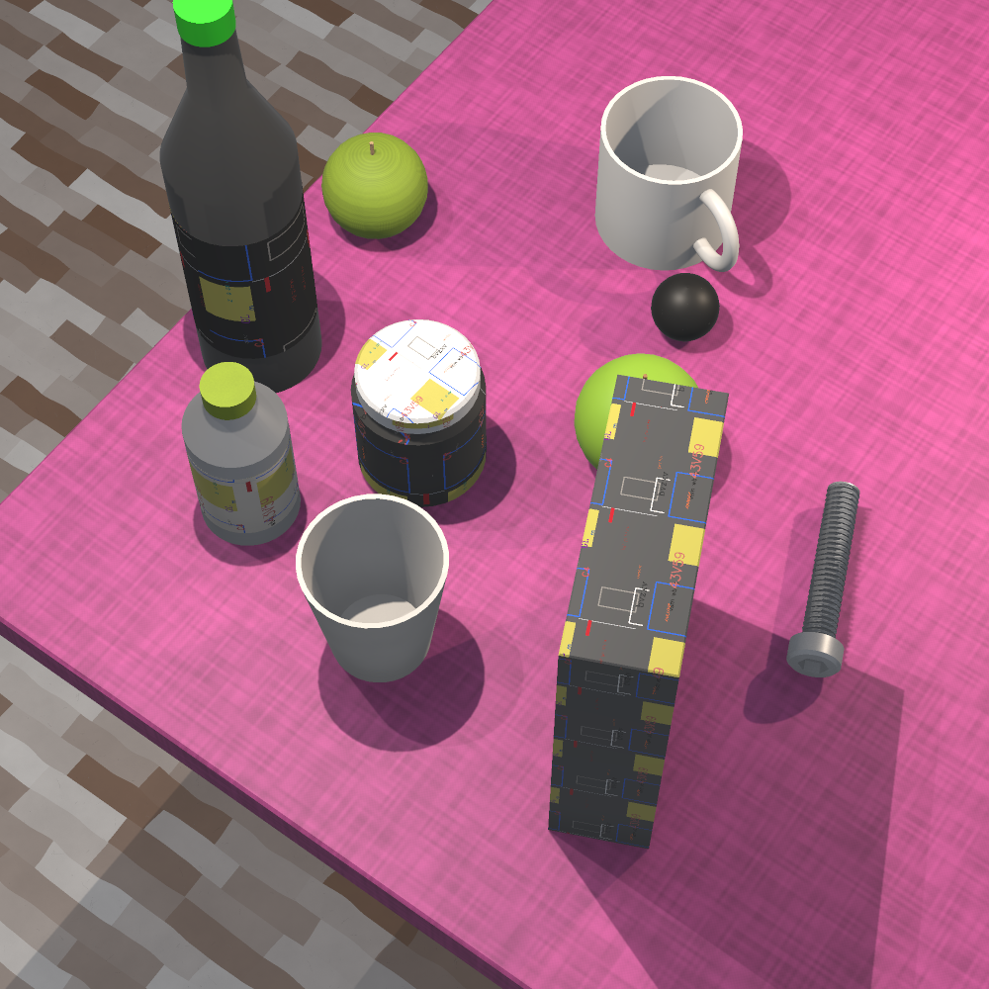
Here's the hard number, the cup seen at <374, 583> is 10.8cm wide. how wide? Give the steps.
Real size ~ 10.8 cm (from the question)
Answer: 10.8 cm
